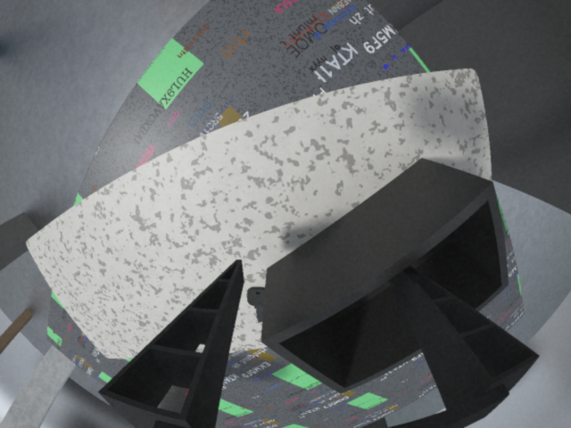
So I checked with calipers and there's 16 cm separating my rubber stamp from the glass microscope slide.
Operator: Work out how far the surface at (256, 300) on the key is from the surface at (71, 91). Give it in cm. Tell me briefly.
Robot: Approximately 161.1 cm.
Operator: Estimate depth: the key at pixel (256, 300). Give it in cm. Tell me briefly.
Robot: The key at pixel (256, 300) sits about 20.9 cm away.
